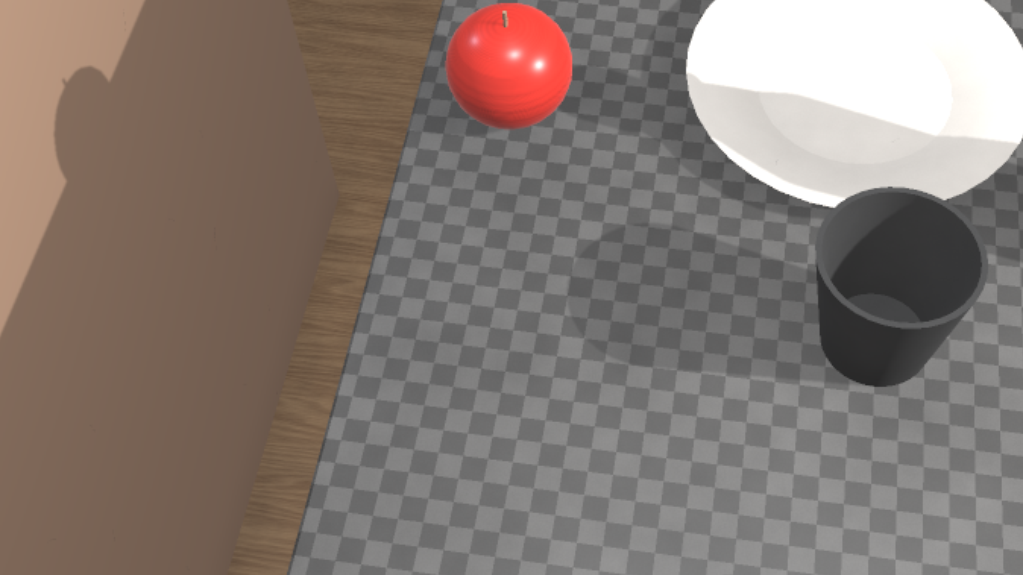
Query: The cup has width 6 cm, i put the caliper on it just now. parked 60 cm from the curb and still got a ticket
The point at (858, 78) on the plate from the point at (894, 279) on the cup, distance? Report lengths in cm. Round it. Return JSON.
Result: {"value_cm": 11}
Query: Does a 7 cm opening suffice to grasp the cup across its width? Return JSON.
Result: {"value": true}
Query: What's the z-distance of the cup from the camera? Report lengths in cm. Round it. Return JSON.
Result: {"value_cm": 54}
